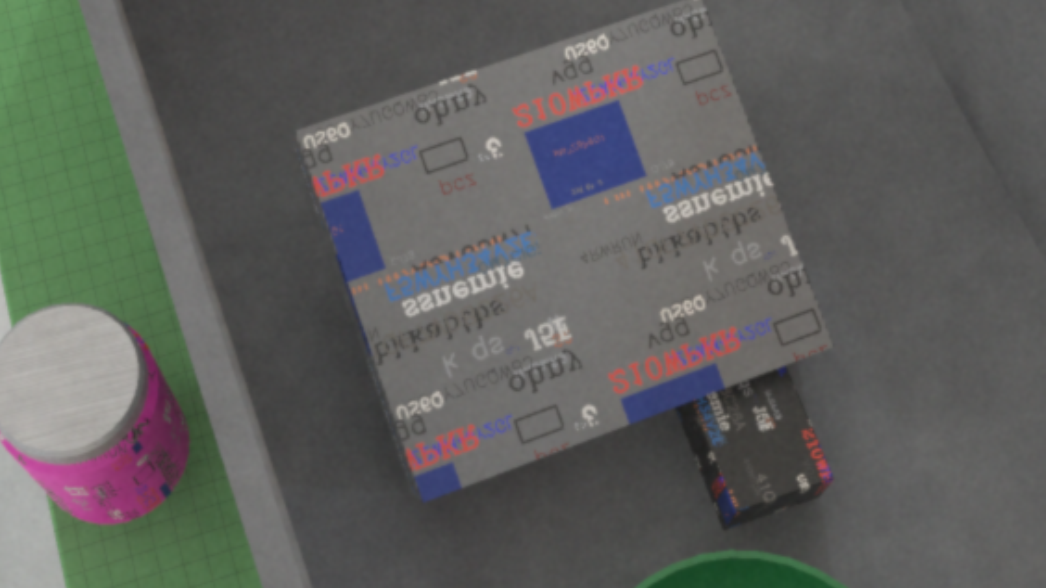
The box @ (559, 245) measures 19.2 cm across.
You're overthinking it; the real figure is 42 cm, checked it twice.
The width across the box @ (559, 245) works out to 42 cm.
